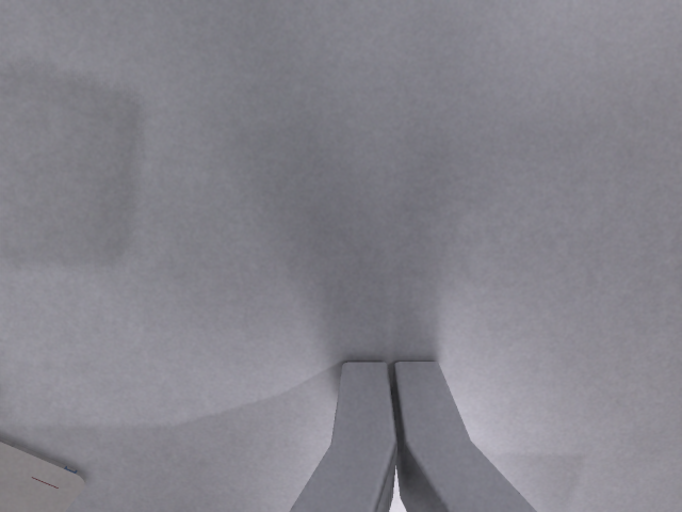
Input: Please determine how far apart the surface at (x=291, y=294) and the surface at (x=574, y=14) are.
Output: About 54 mm.
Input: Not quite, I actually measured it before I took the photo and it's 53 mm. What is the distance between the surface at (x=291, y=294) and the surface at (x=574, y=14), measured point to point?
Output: 53 mm.
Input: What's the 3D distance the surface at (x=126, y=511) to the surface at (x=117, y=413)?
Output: About 29 mm.
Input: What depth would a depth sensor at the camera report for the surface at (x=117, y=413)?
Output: About 99 mm.
